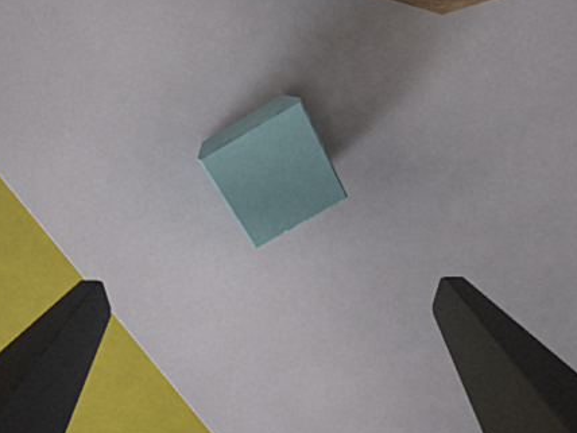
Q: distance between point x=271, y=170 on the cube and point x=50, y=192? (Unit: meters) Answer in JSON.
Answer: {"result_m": 0.117}
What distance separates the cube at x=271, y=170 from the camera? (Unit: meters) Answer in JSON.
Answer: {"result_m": 0.148}
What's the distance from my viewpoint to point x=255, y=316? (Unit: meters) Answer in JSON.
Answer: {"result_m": 0.224}
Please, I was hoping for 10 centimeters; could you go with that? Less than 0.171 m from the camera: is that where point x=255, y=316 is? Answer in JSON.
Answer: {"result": false}
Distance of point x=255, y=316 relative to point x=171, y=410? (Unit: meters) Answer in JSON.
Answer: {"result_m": 1.134}
